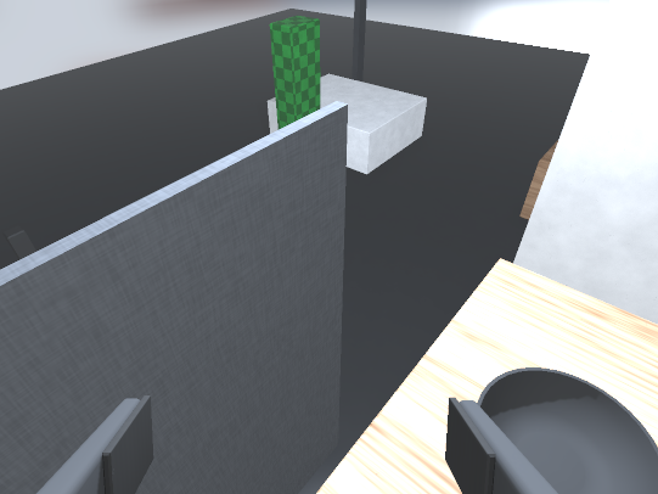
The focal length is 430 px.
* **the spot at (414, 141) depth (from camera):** 264.4 centimeters
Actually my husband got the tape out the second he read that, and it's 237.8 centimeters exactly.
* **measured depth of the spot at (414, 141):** 237.8 centimeters
